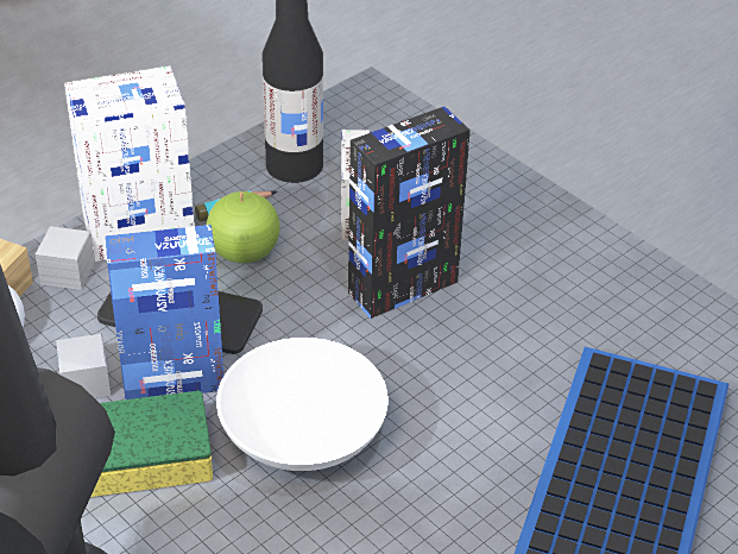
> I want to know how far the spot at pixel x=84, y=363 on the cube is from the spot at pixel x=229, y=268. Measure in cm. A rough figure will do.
20
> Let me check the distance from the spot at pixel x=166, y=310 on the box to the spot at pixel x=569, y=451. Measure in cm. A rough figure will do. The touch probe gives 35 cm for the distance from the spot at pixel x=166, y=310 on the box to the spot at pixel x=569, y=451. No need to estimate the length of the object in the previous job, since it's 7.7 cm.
35
